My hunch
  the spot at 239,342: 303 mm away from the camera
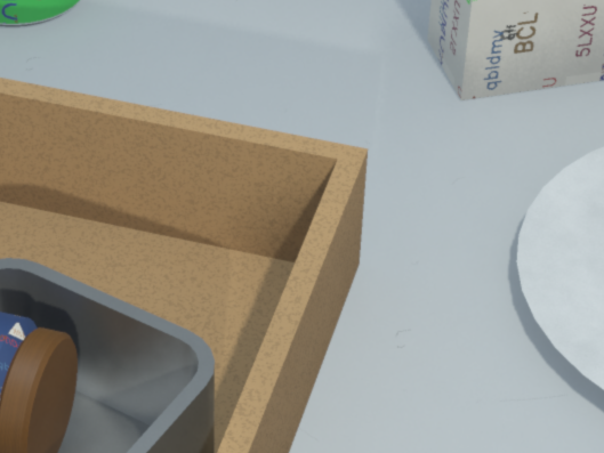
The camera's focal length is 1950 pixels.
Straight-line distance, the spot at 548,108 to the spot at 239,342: 259 mm.
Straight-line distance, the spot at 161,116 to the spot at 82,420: 159 mm.
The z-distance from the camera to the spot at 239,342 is 940 mm.
